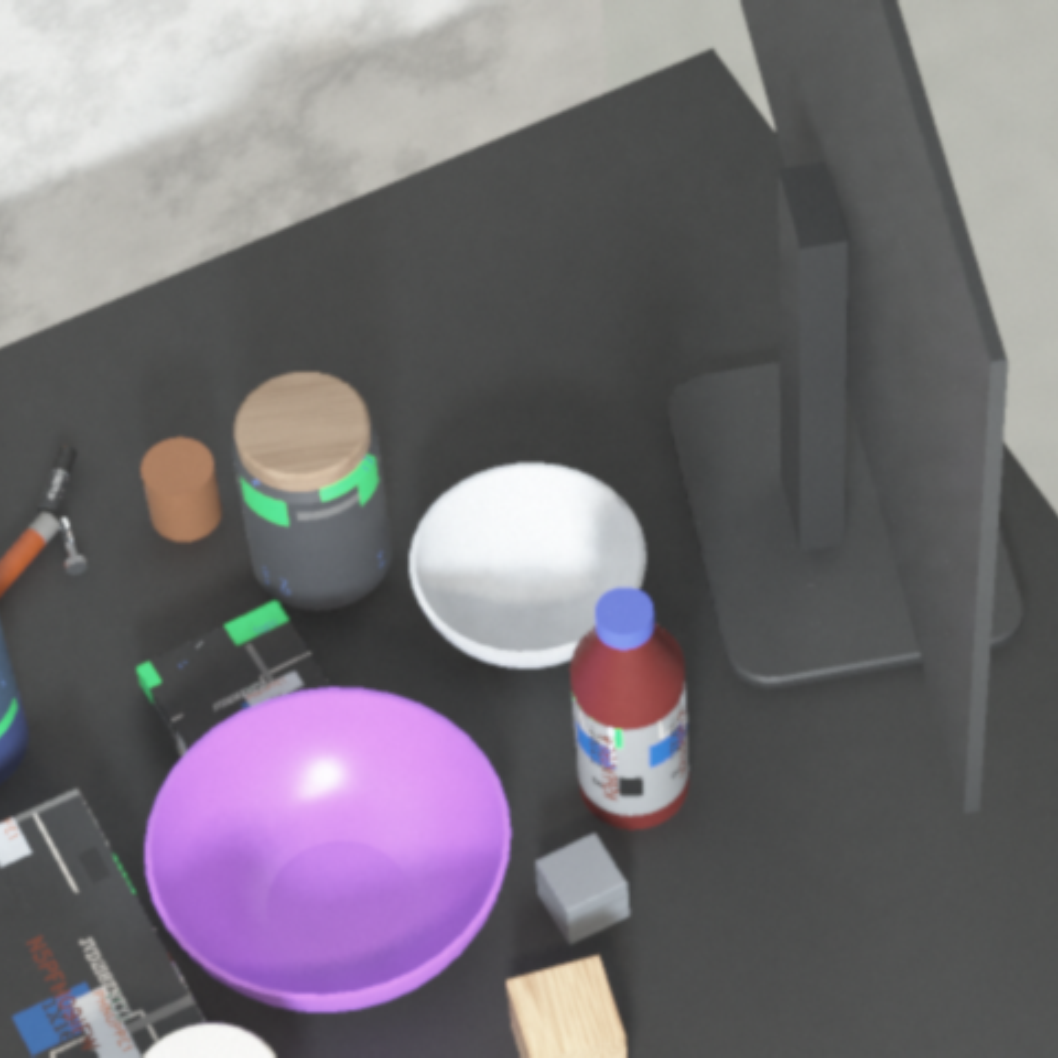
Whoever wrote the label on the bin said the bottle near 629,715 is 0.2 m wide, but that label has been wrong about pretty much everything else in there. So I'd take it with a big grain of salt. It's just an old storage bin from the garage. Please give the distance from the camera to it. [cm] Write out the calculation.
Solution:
Real span ≈ 5.8 cm
Opposite edges: (574, 710), (685, 705)
Apparent span = √((685 - 574)² + (710 - 705)²) = 111 px
Focal length ≈ 4270 px
Depth = focal length × real span / apparent span = 4270 × 5.8 / 111 = 223.1 cm
